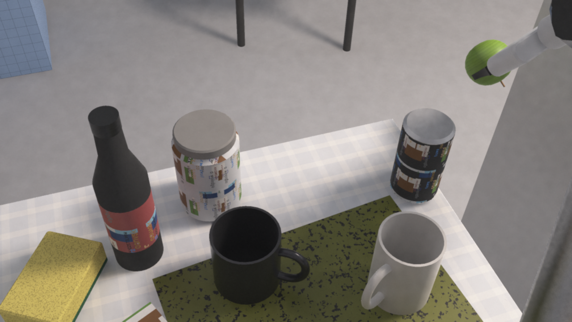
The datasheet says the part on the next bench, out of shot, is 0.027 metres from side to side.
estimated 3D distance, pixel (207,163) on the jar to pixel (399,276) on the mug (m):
0.26
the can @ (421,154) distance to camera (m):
0.76
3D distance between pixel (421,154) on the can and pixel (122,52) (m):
1.61
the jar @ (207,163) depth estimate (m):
0.72
